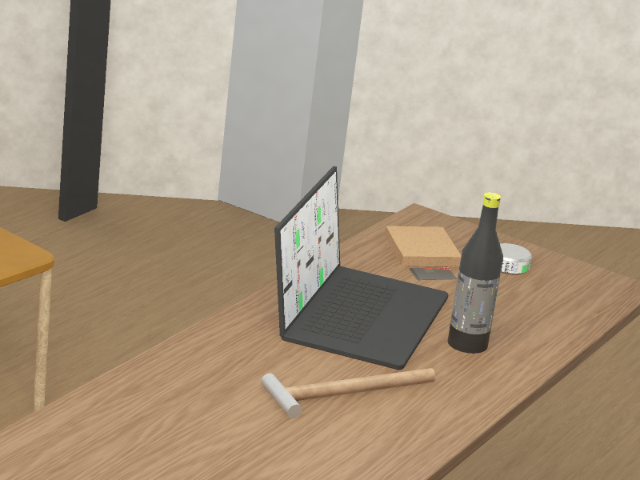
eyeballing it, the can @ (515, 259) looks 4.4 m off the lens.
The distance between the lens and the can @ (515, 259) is 3.52 m.
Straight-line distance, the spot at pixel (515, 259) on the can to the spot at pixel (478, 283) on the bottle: 0.4 m.
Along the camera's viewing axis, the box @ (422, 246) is 3.55 m out.
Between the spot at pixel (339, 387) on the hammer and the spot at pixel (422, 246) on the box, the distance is 0.65 m.
